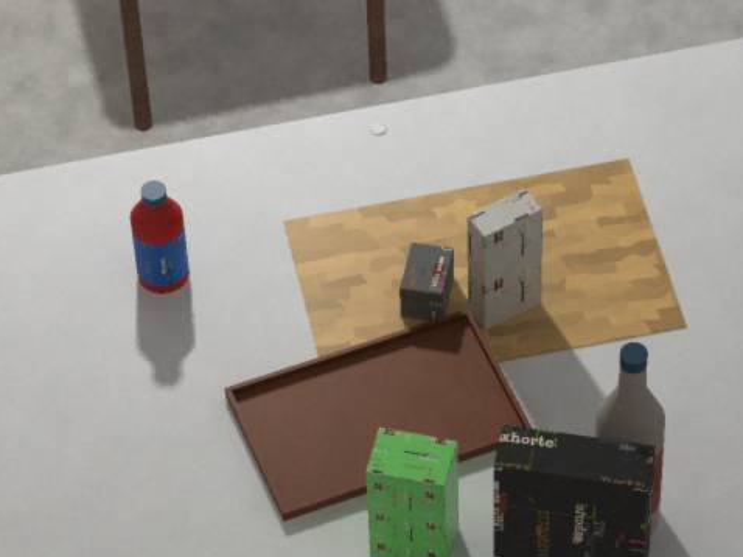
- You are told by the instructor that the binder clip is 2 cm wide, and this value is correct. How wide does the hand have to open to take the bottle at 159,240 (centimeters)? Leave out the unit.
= 6
